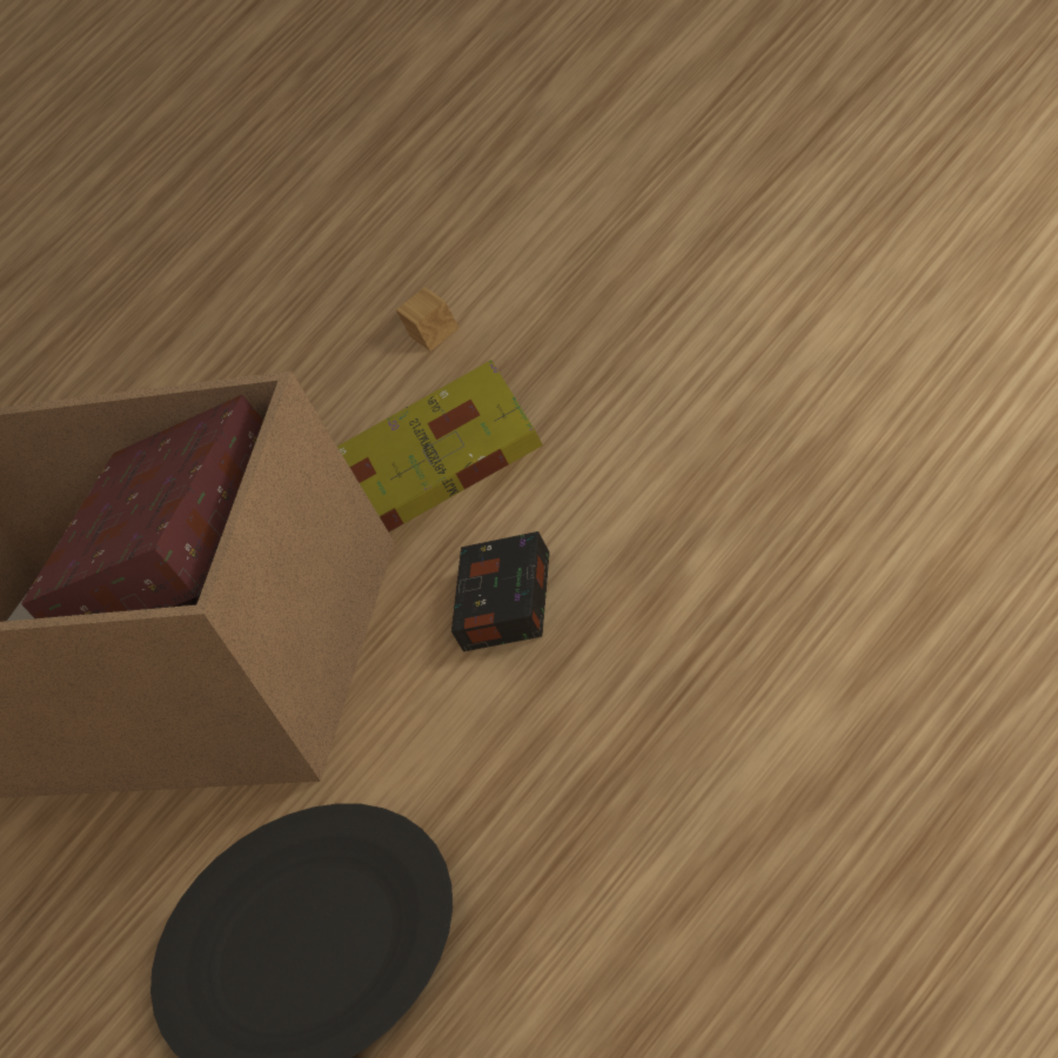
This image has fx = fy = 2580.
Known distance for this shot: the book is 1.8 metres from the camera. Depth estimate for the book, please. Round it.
1.8 metres
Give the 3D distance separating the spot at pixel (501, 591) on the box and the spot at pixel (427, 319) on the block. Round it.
0.3 metres
